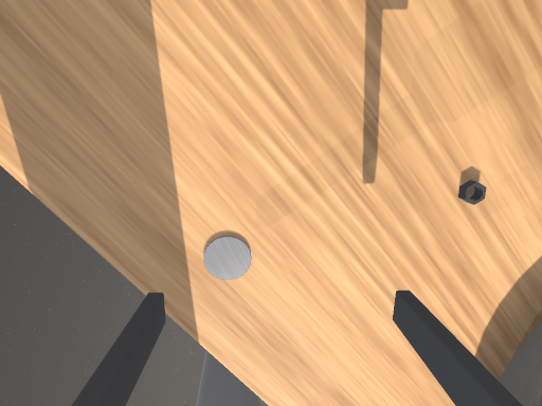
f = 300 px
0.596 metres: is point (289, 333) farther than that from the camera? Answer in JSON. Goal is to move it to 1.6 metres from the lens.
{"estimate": false}

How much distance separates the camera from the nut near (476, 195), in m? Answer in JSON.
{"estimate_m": 0.142}

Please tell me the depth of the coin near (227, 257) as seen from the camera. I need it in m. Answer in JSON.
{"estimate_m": 0.14}

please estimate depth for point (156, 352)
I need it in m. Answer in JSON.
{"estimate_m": 0.945}

